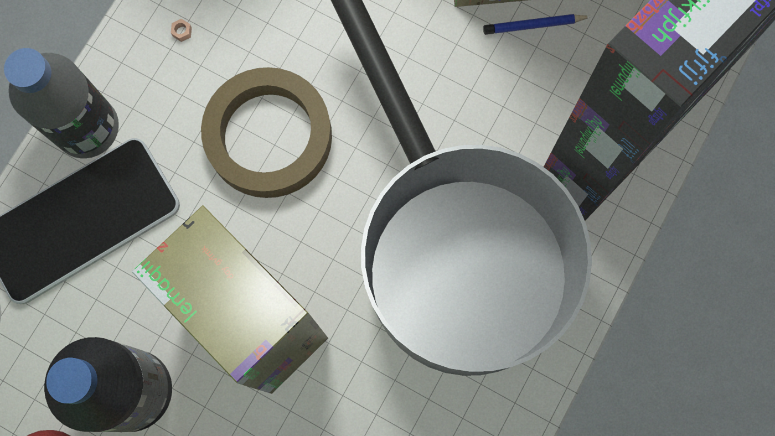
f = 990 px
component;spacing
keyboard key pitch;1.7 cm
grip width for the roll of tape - 10.7 cm
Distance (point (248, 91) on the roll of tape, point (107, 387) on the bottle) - 28.5 cm
